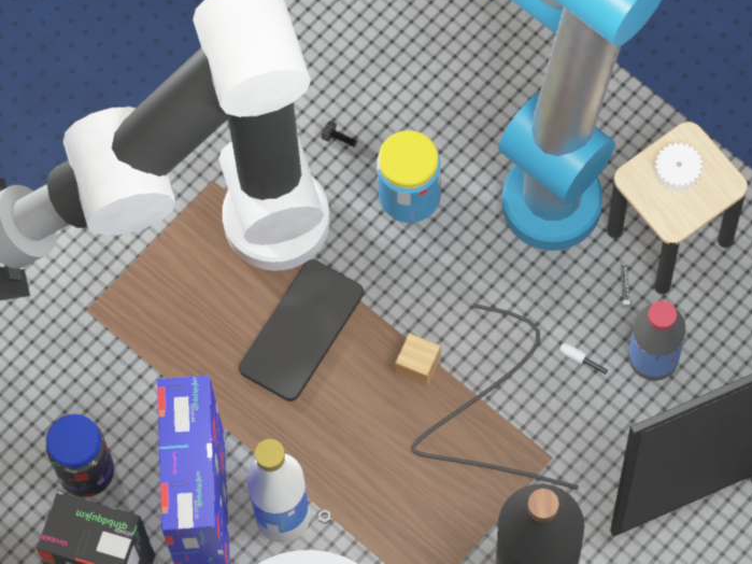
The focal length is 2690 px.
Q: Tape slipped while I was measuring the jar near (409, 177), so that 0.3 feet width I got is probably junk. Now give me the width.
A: 0.2 feet, roughly.
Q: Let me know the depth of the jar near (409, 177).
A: 9.8 feet from the camera.
